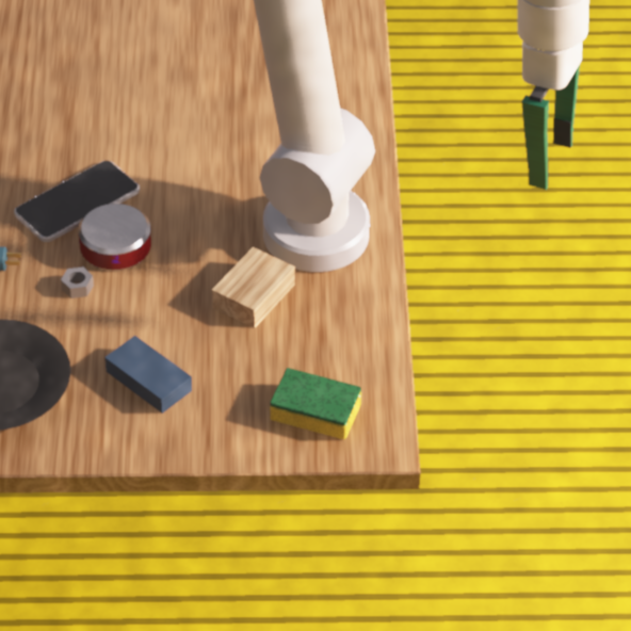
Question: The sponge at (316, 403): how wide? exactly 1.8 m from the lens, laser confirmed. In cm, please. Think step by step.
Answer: Depth = 180.0 cm (given)
Opposite edges: (308, 429), (322, 376)
Size in the image = √((322 − 308)² + (429 − 376)²) = 55 px
Focal length ≈ 2210 px
Real size = depth × size in the image / focal length = 180.0 × 55 / 2210 = 4.5 cm
